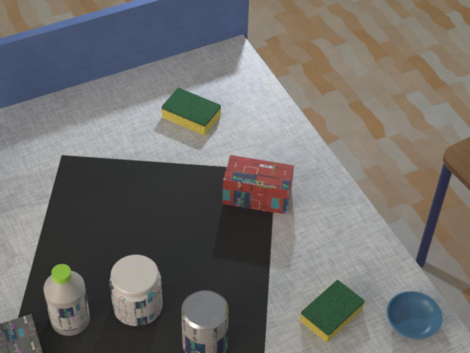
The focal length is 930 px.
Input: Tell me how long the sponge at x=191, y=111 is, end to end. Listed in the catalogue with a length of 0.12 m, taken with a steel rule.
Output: 0.12 m
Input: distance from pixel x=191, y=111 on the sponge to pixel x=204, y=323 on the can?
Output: 0.61 m
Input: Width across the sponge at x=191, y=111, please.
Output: 0.08 m
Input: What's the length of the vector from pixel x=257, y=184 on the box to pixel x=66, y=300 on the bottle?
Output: 0.46 m
